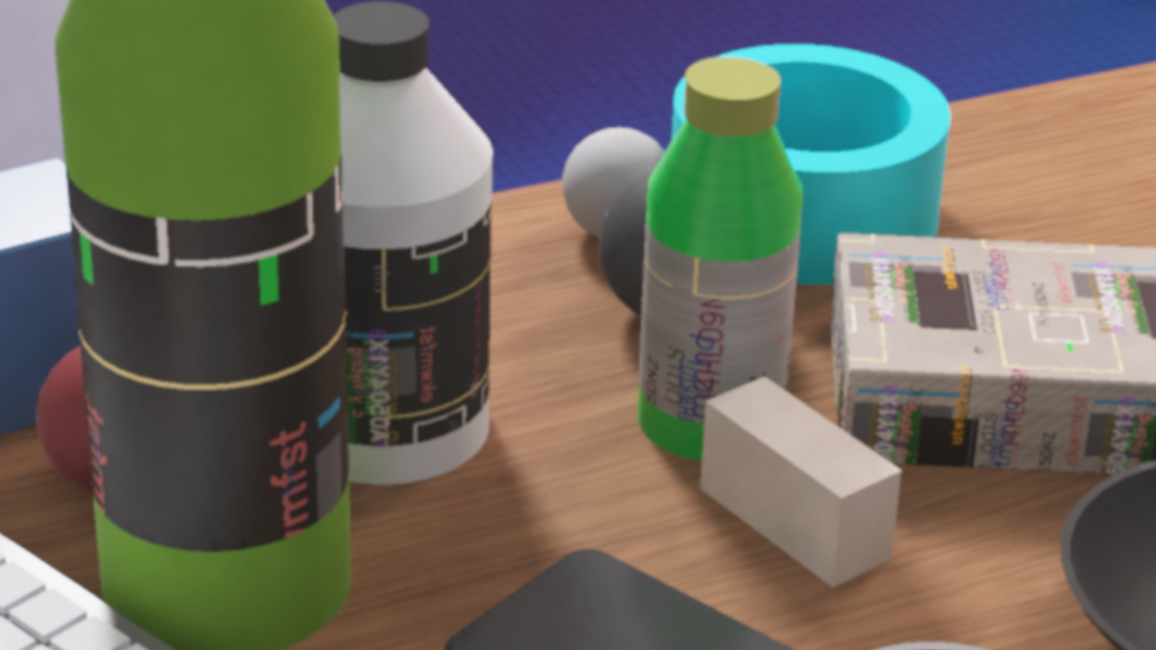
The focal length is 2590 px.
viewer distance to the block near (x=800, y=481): 80.6 centimetres
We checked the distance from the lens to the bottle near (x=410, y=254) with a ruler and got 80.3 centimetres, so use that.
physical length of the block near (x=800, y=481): 7.4 centimetres
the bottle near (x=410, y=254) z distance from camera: 80.3 centimetres
